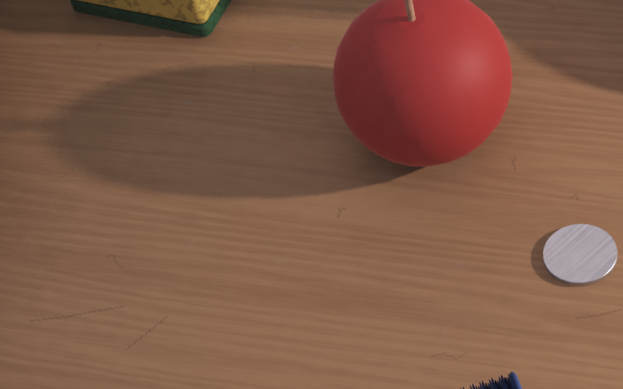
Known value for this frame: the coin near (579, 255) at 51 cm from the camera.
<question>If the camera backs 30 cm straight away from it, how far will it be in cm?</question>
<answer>81 cm</answer>
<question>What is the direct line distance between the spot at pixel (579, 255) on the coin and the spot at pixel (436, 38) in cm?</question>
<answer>8.1 cm</answer>
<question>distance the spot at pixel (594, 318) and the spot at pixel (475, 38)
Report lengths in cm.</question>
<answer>9.5 cm</answer>
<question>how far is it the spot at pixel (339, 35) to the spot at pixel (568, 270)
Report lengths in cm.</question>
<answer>13.7 cm</answer>
